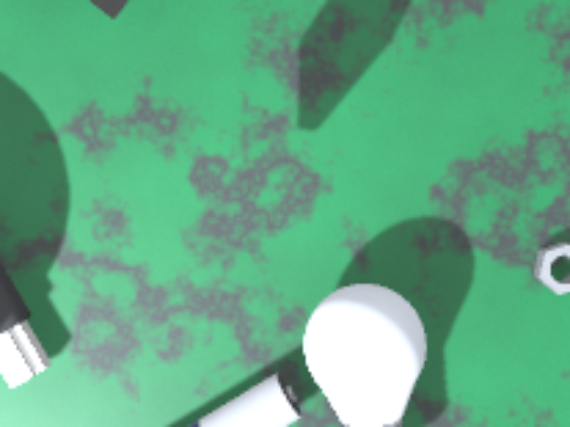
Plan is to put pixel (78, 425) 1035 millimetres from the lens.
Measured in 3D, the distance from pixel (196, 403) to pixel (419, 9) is 133 millimetres.
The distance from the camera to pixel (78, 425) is 264 millimetres.
